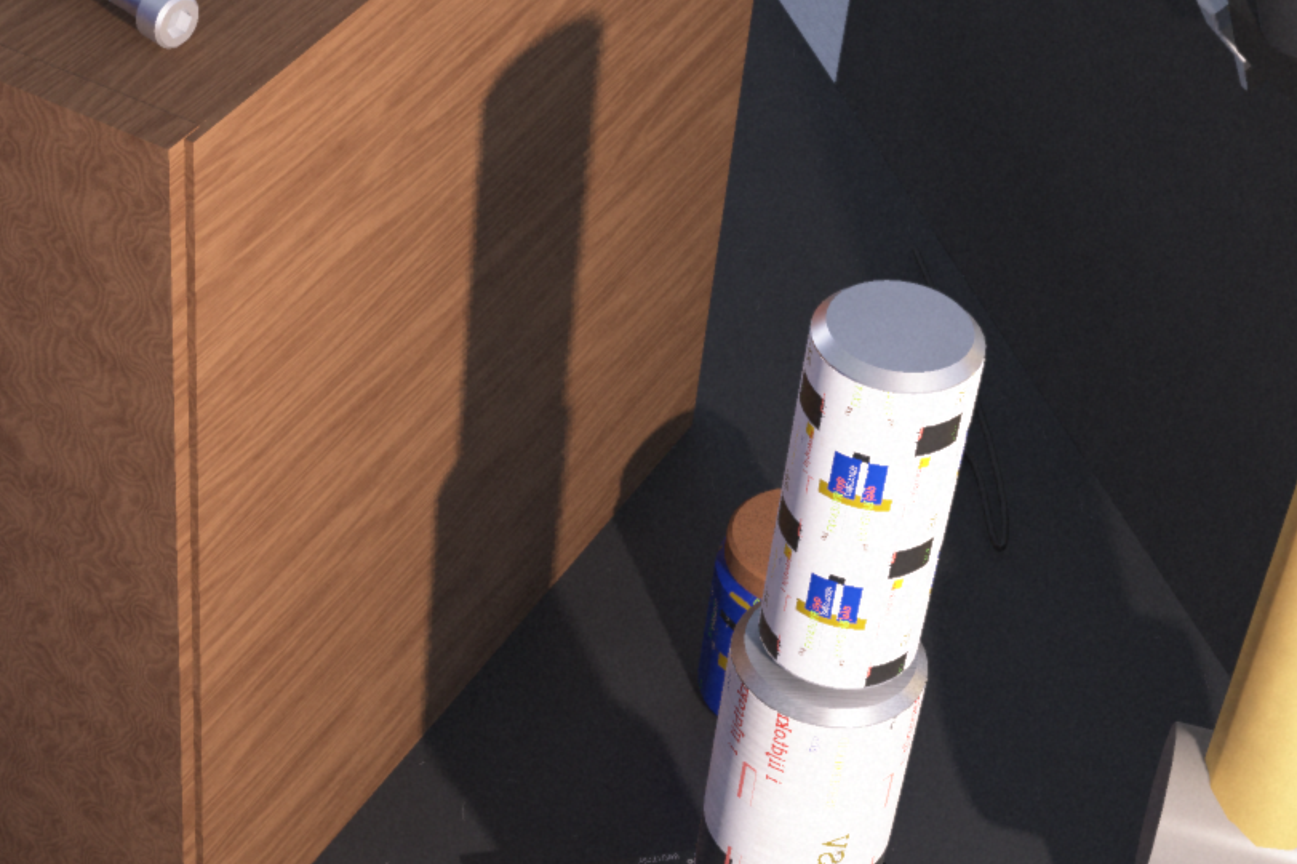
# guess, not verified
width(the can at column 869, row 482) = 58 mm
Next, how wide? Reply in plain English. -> 52 mm, roughly.
